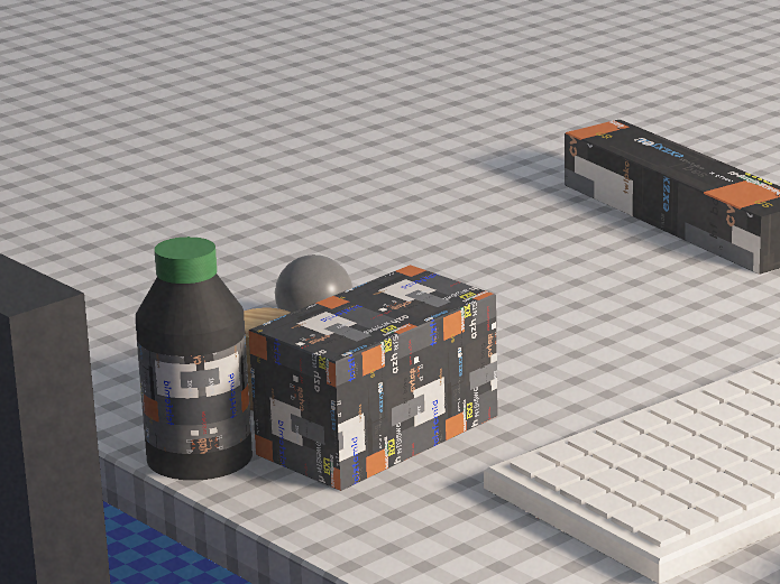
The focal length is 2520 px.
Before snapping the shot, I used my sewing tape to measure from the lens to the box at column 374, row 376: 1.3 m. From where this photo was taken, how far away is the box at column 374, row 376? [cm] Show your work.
Depth ≈ 130.0 cm (your figure)
There's nothing to calculate: the depth is 130.0 cm.
